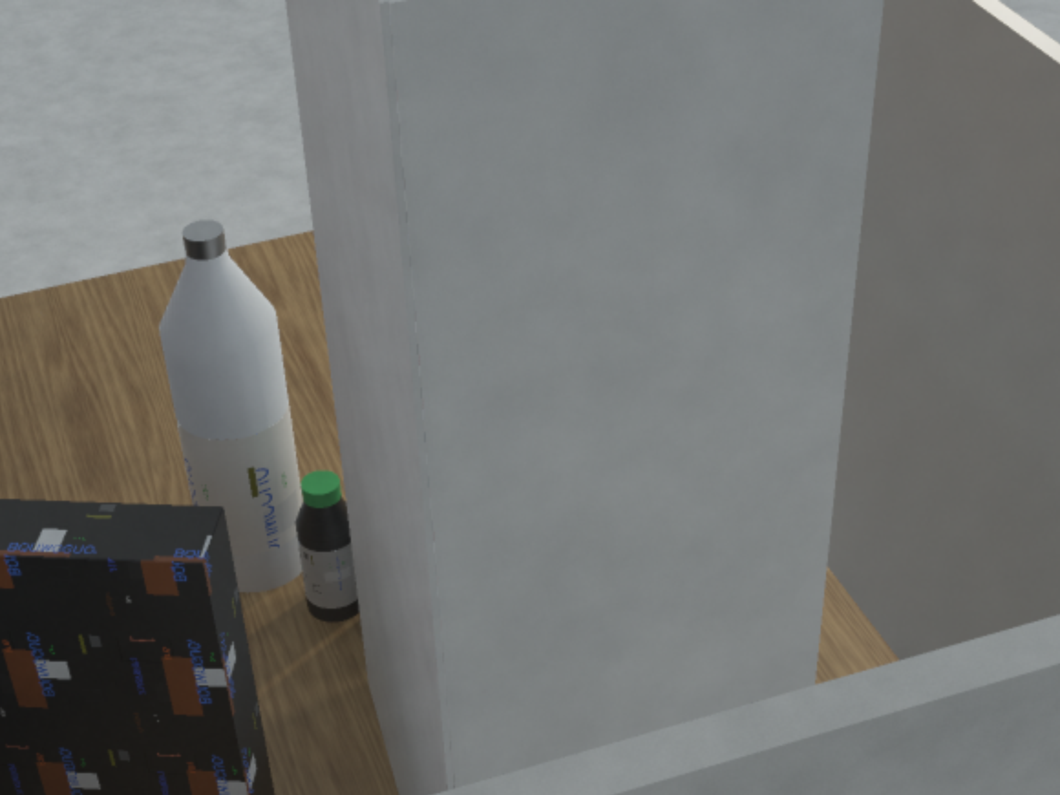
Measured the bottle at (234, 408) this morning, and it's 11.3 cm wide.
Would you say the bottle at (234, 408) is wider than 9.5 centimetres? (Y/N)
Y

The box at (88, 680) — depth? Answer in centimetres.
151.1 centimetres

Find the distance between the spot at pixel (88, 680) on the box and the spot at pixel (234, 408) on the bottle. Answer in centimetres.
41 centimetres

